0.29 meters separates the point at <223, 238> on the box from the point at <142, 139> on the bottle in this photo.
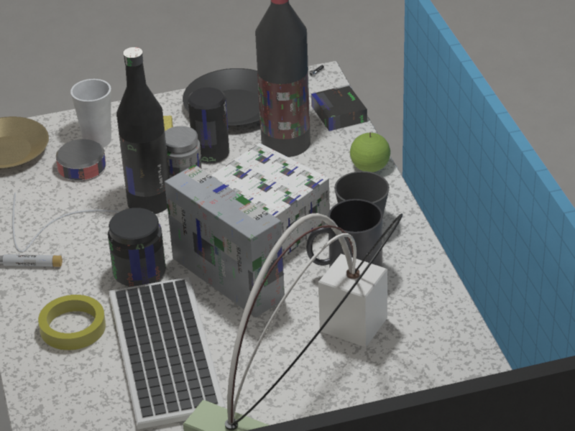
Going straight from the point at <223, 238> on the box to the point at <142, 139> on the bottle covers 0.29 meters.
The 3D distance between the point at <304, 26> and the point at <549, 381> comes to 1.2 meters.
